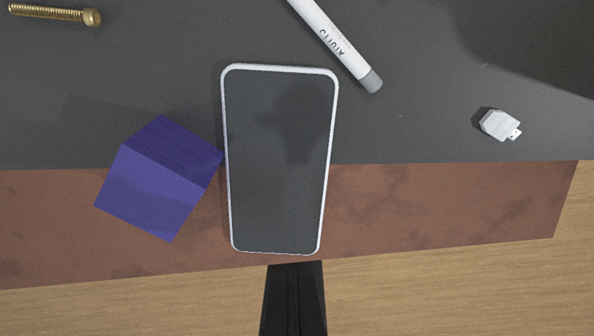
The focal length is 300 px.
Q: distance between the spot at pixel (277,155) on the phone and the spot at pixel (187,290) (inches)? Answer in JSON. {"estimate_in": 62.1}
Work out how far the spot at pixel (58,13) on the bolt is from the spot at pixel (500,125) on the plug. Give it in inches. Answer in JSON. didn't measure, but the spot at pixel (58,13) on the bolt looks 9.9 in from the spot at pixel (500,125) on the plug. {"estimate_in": 10.1}
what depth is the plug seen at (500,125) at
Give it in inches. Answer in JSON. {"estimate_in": 7.2}
